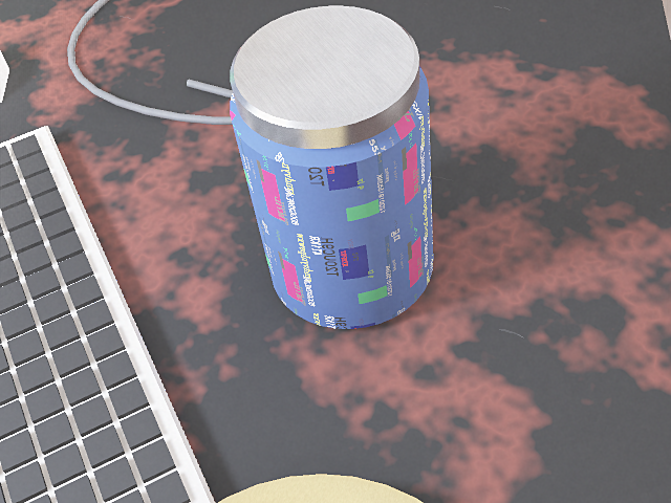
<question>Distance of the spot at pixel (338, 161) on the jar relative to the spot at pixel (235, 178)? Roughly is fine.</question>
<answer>19 centimeters</answer>
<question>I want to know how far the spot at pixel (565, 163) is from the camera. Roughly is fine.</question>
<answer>53 centimeters</answer>
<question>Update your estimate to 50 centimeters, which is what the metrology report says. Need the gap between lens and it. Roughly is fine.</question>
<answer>50 centimeters</answer>
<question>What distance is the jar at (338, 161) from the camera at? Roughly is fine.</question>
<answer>35 centimeters</answer>
